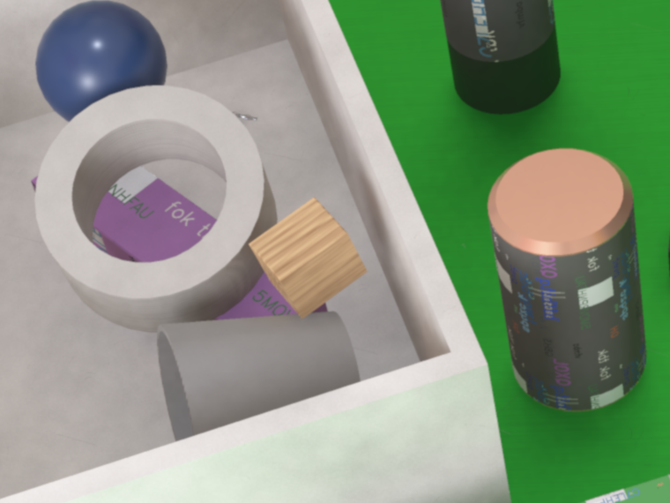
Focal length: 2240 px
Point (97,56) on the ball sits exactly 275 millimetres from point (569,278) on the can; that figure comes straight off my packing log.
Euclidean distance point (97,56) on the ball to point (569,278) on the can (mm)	275
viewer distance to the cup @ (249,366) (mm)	1043
